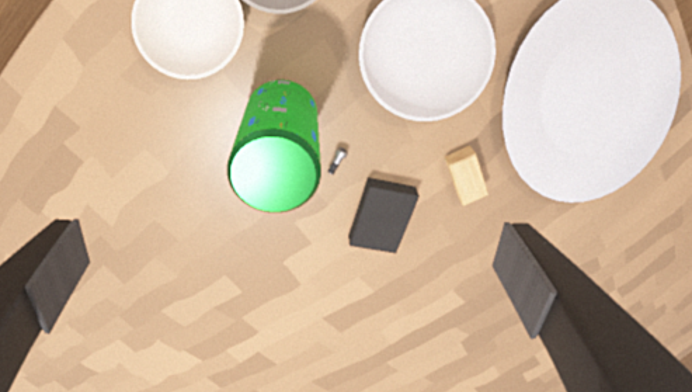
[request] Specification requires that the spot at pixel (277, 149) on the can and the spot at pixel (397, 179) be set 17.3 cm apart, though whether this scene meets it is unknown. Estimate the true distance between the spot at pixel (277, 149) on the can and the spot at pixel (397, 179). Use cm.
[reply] 18.9
